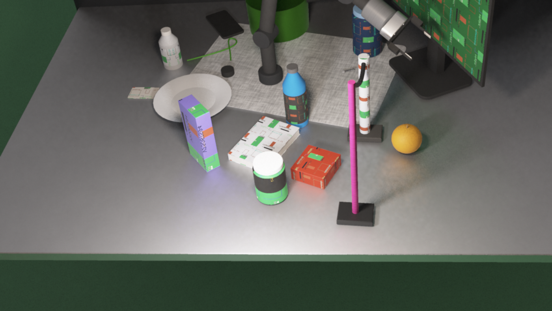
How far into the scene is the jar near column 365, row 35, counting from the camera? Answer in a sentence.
It's about 2.17 metres away.

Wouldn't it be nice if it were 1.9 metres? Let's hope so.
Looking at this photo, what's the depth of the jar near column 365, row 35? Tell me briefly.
2.17 metres from the camera.

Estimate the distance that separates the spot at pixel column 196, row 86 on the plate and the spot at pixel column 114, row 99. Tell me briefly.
Estimated: 0.25 metres.

